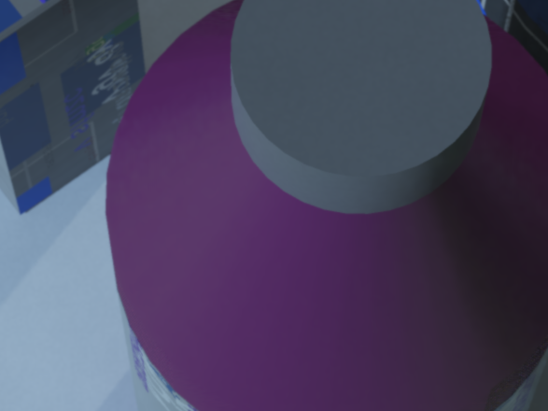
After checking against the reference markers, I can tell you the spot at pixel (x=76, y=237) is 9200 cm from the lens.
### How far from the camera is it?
9200 cm can't be right. It looks like about 46.9 cm.

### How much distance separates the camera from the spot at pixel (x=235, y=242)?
around 32.8 cm

